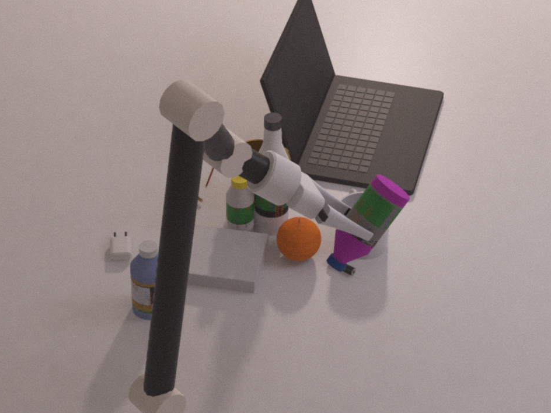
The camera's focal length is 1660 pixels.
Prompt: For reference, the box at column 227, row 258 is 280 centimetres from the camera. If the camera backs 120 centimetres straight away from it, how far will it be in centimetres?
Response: 400

